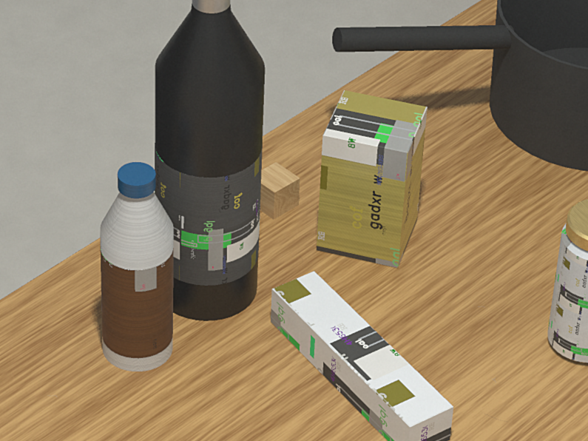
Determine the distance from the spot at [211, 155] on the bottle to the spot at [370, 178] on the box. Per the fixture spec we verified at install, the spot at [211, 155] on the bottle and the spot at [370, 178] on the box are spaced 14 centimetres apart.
14 centimetres
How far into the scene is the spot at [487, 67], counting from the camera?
Depth: 179 centimetres.
